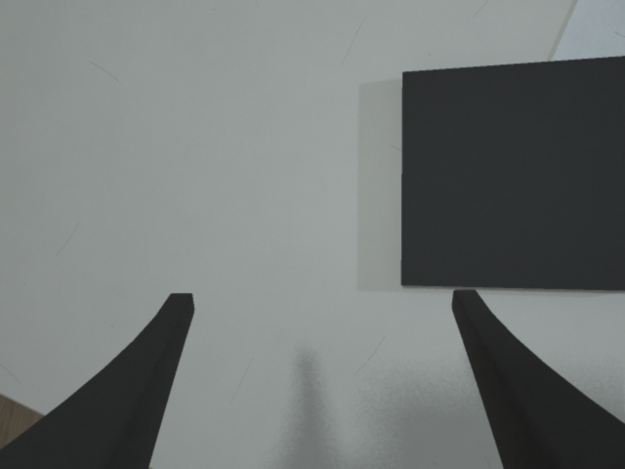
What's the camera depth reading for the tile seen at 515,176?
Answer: 215 millimeters.
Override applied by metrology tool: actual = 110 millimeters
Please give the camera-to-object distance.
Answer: 110 millimeters.
